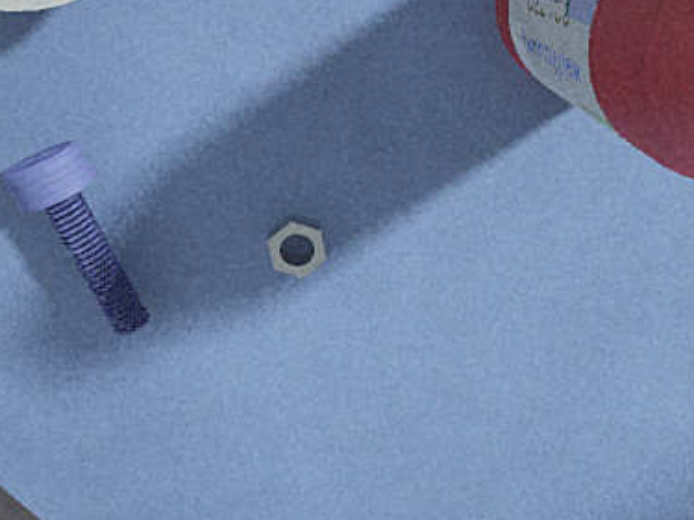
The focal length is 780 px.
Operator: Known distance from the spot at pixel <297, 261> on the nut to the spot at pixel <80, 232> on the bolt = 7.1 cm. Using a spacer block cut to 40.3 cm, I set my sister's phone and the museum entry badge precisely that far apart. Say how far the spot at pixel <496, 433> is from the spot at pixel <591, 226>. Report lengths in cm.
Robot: Straight line: 8.9 cm.
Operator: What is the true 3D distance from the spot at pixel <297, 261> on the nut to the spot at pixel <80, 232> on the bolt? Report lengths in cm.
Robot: I get 7.1 cm.
